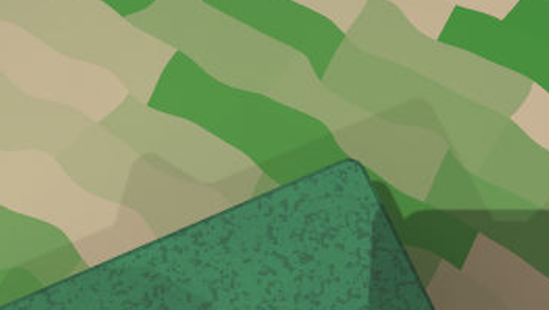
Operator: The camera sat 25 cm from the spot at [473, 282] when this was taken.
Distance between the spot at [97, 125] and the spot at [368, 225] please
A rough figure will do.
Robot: 10 cm.
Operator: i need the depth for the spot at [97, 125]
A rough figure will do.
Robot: 26 cm.
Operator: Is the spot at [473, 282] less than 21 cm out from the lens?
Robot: No.
